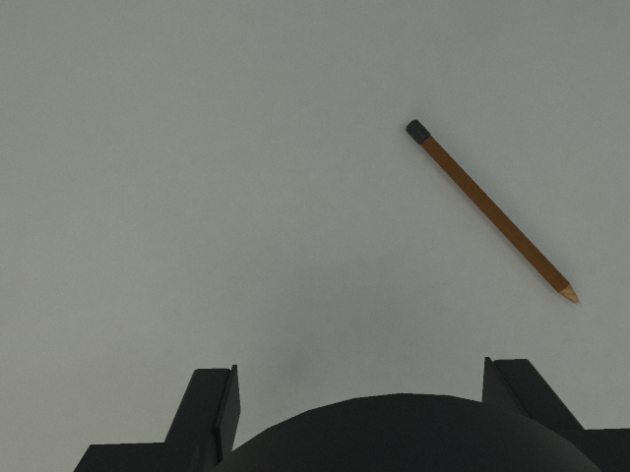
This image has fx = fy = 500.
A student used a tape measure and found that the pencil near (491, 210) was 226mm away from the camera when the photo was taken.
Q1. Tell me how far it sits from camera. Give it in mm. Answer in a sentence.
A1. Relative to the camera, the pencil near (491, 210) sits at a depth of 226mm.

